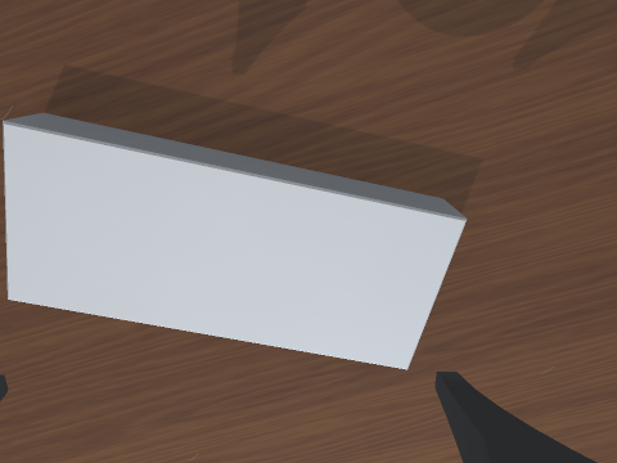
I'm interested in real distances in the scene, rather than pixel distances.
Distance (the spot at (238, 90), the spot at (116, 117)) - 4.8 centimetres.
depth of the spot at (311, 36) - 15.2 centimetres.
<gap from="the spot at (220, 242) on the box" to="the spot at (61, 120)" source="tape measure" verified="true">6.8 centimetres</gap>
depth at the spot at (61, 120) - 13.8 centimetres.
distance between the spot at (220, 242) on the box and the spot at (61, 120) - 6.8 centimetres.
